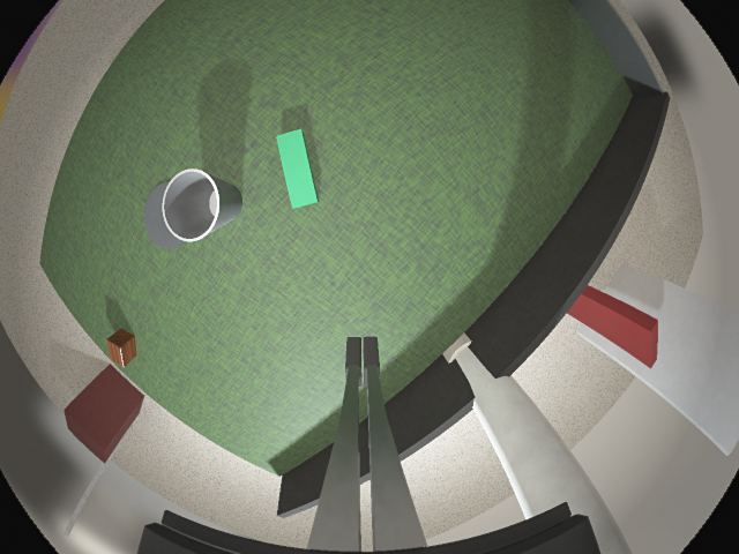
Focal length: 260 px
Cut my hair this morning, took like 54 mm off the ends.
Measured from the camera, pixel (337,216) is 344 mm away.
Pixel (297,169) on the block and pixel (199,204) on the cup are 145 mm apart.
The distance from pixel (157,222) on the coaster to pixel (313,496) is 587 mm.
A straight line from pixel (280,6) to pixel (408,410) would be 714 mm long.
